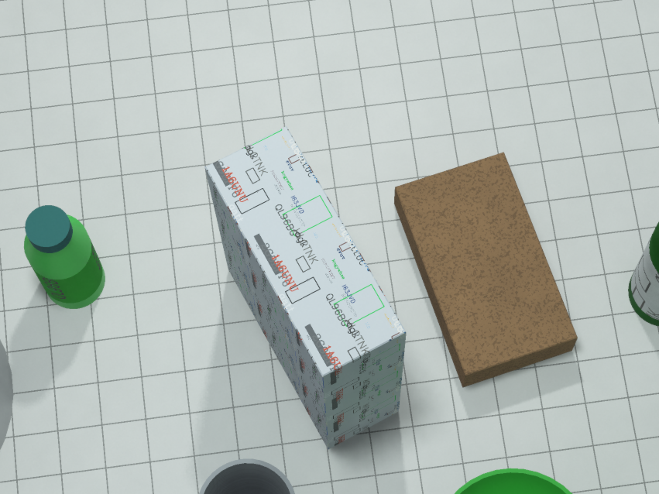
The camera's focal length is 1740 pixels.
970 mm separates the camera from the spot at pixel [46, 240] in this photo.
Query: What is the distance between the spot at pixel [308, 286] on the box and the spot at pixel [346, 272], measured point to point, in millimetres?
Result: Around 21 mm
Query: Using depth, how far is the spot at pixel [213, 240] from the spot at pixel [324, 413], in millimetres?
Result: Around 173 mm
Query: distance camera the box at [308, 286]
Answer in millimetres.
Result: Around 881 mm
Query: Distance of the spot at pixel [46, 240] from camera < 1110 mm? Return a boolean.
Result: True
